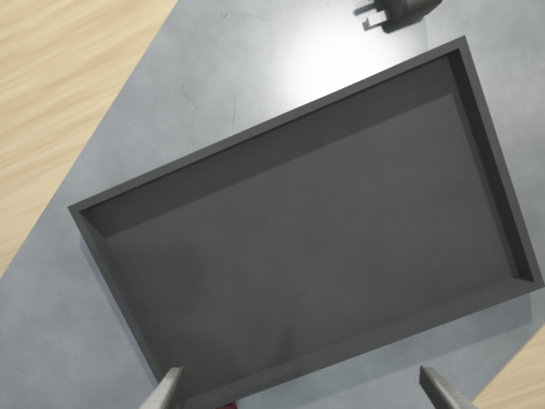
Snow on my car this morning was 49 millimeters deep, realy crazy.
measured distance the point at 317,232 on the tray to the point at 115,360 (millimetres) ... 194
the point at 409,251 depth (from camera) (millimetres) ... 280
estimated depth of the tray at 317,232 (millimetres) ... 279
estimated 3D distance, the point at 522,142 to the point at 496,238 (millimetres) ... 72
